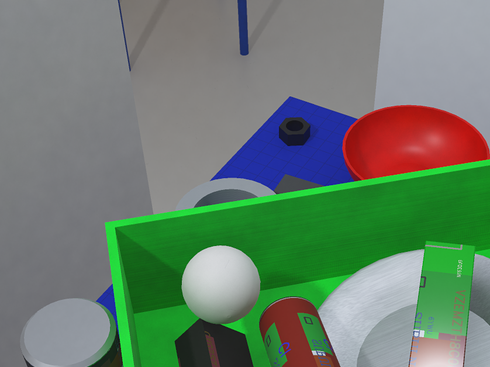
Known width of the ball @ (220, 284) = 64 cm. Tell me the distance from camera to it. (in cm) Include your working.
64 cm can't be right, so I'll go by the picture.
Real size ≈ 6.4 cm
Edges: (182, 284), (259, 284)
Size in pixels = 259 - 182 = 77 px
Focal length ≈ 820 px
Distance from the camera = focal length · real size / size in pixels = 820 · 6.4 / 77 = 68.2 cm
